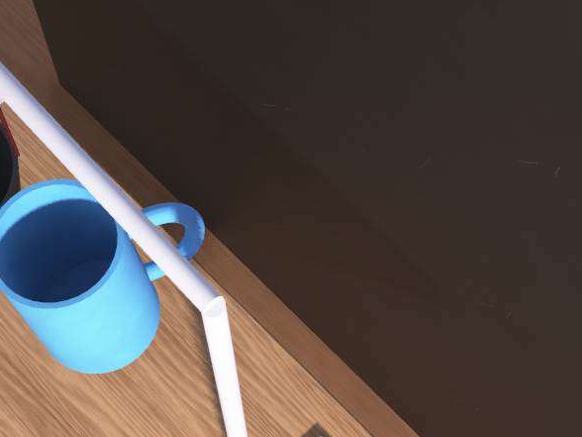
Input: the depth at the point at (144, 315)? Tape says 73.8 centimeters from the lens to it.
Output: 73.8 centimeters
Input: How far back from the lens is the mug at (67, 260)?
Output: around 77.1 centimeters
